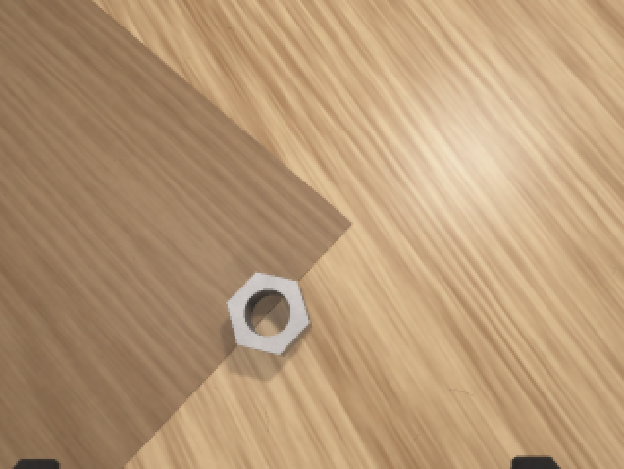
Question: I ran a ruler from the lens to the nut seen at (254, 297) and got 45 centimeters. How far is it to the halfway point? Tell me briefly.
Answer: That would be 22.5 centimeters.

